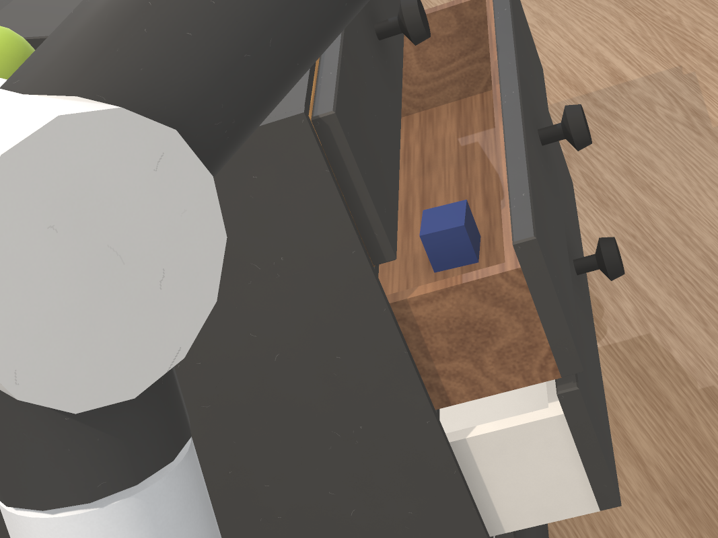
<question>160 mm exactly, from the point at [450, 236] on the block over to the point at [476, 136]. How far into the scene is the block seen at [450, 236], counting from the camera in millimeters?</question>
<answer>939 mm.</answer>
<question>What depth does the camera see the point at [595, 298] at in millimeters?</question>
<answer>1238 mm.</answer>
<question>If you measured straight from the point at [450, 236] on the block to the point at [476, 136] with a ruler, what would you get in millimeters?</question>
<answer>160 mm.</answer>
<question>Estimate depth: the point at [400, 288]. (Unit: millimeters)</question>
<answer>956 mm.</answer>
